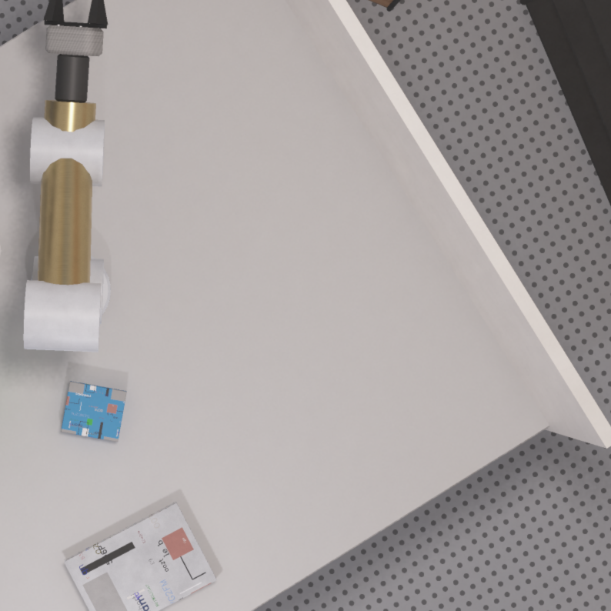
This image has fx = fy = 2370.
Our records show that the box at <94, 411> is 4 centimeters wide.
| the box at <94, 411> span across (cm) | 4 |
